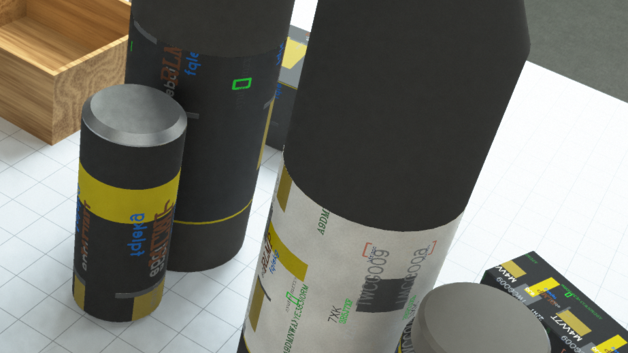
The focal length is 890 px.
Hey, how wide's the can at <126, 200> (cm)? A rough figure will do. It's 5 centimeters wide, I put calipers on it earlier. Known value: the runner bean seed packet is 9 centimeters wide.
5 centimeters

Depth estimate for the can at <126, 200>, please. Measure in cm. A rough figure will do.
44 centimeters

